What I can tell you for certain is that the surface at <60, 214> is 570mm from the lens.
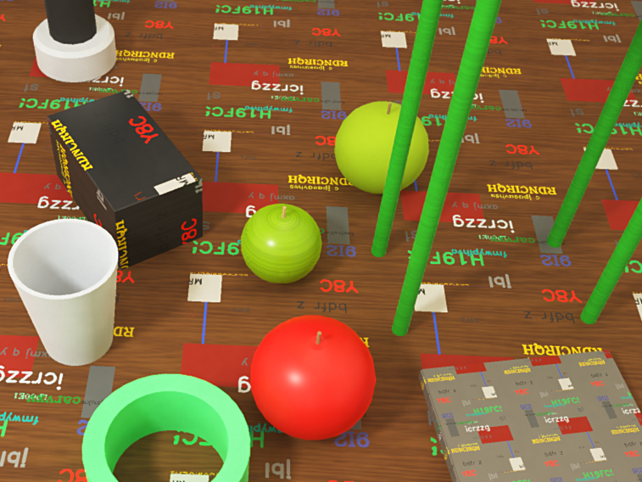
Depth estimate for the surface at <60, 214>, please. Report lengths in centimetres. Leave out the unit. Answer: 57
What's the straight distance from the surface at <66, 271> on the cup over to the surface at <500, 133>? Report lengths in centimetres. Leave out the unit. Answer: 34.8
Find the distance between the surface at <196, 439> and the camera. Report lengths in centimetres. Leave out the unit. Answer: 46.4
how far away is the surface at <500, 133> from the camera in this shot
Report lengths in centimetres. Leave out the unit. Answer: 67
